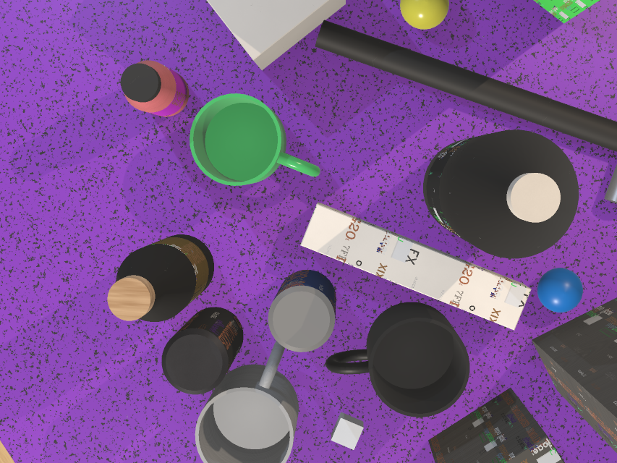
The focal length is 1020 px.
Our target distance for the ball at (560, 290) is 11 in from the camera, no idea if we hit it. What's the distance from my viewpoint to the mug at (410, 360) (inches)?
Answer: About 36.8 in.
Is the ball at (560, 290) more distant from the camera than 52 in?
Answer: No.
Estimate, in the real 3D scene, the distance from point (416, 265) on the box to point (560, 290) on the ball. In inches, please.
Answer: About 5 in.
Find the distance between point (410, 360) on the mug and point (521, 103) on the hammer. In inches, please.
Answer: About 9.9 in.
